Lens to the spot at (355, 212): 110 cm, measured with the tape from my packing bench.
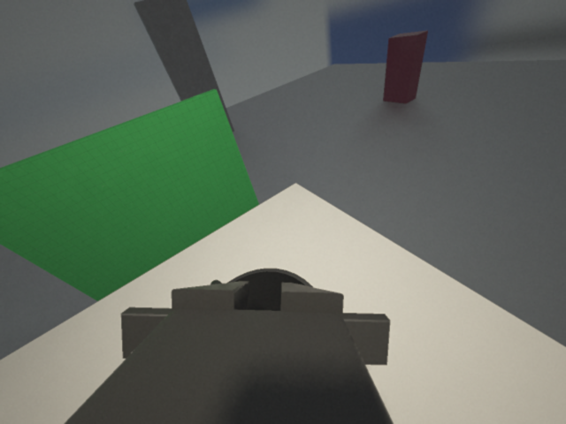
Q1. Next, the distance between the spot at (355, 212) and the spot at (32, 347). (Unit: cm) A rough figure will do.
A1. About 109 cm.

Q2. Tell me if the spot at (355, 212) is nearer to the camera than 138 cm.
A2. Yes.

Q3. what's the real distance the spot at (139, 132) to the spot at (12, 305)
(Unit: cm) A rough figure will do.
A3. About 154 cm.

